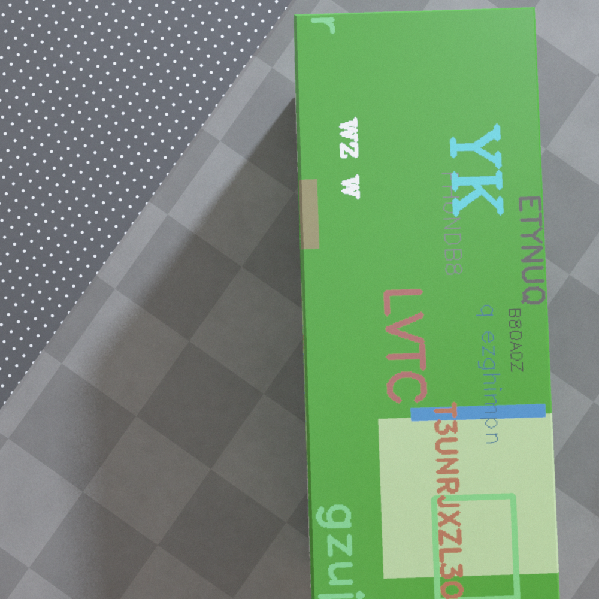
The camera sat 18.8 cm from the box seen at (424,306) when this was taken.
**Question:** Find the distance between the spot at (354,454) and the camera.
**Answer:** 18.7 cm

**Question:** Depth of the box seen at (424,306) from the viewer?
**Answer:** 18.8 cm

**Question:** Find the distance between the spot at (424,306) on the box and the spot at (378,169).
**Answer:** 4.2 cm

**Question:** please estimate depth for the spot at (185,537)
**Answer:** 25.5 cm

